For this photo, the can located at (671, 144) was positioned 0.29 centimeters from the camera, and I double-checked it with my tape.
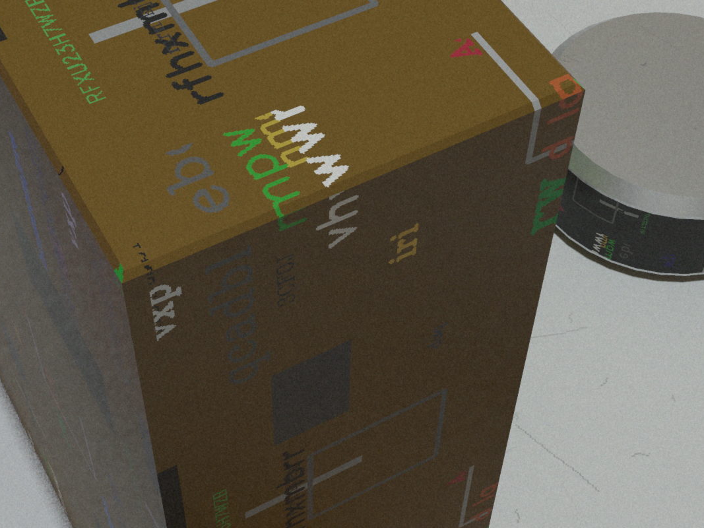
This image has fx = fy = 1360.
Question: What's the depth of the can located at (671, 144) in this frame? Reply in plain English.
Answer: About 39.3 centimeters, going by the photo. Is 0.29 centimeters a typo?

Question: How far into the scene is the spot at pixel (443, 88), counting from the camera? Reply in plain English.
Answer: 16.2 centimeters or so.

